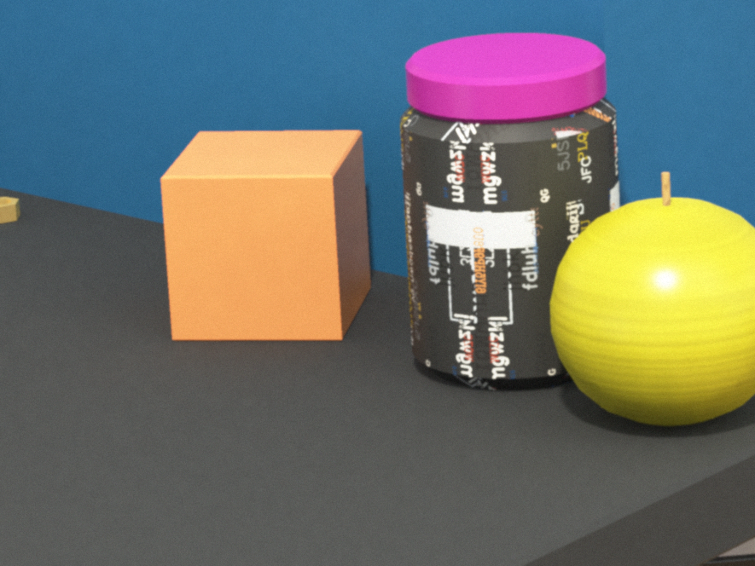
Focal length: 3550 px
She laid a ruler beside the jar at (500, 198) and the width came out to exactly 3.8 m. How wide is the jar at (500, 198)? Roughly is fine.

3.8 m can't be right. It looks like about 0.07 m.

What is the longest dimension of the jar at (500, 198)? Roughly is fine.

Approx. 0.12 m.

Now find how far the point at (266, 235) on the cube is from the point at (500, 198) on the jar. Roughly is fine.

Approx. 0.11 m.

